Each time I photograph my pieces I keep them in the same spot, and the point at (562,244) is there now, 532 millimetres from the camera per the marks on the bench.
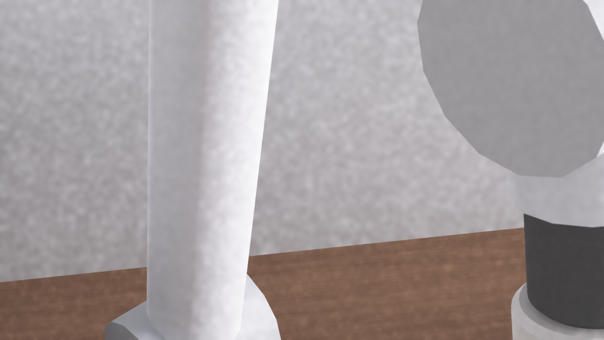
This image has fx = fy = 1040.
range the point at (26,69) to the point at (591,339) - 874 millimetres
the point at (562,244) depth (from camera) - 532 millimetres
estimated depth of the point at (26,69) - 1243 millimetres
